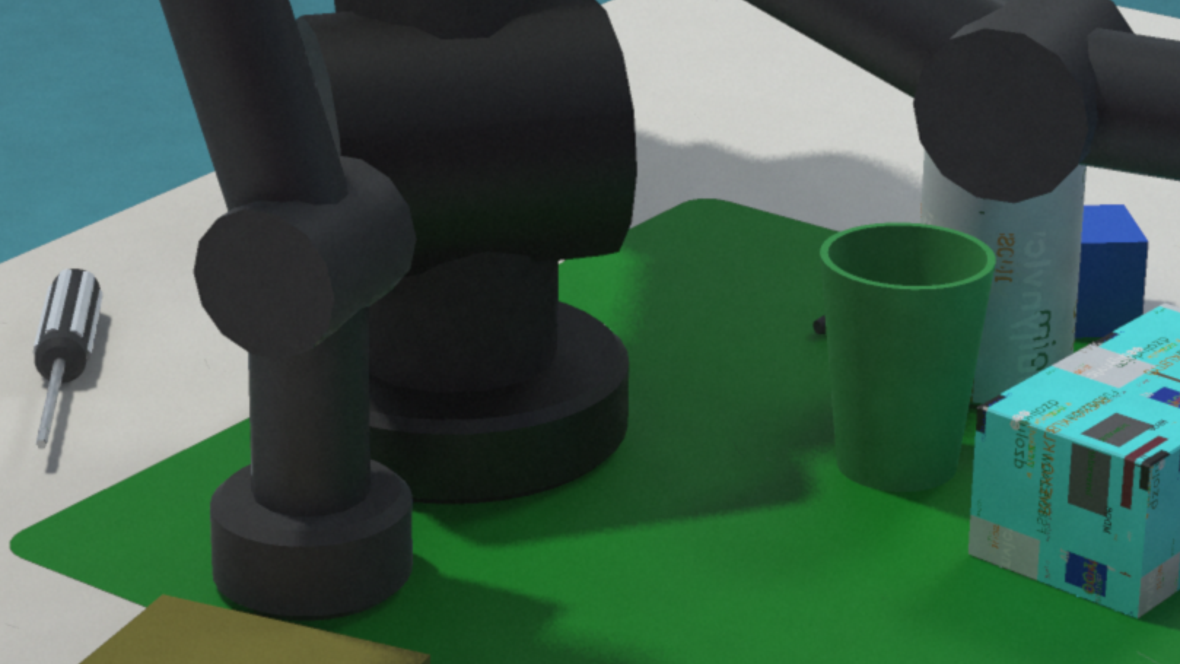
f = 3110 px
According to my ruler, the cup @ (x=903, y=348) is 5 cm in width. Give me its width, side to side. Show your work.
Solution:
Actual span ≈ 5.0 cm, as given
So the width is 5.0 cm.
